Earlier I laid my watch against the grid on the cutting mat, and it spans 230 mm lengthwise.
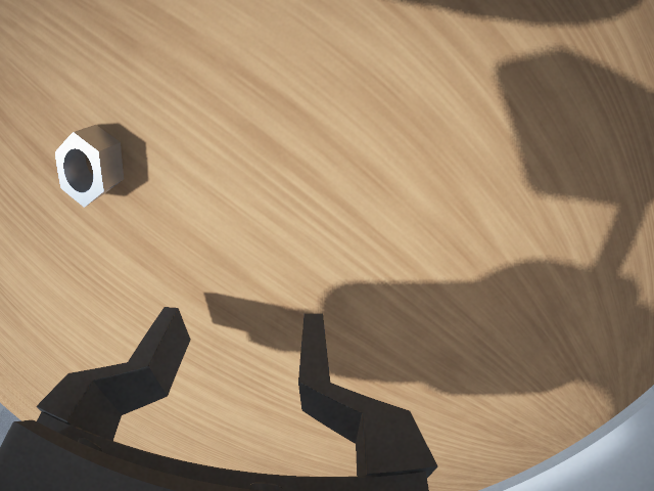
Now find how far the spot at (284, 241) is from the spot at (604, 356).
183 mm

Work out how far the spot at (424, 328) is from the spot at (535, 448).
222 mm

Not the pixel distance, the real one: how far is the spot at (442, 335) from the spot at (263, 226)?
72 mm

